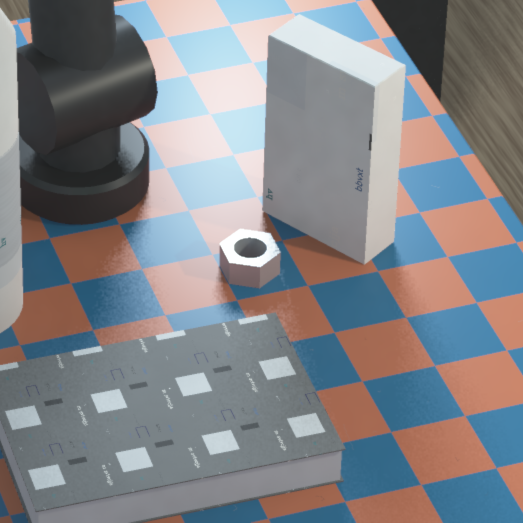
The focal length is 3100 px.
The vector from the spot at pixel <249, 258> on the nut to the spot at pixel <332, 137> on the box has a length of 0.12 metres.
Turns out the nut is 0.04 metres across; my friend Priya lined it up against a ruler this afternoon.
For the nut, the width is 0.04 metres.
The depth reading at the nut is 2.13 metres.
